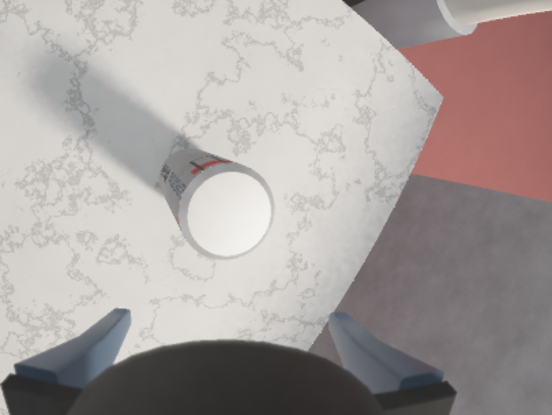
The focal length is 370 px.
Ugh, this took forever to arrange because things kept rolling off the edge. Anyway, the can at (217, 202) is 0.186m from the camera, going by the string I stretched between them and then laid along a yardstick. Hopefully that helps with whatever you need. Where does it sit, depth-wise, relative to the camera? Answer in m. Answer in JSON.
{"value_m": 0.186}

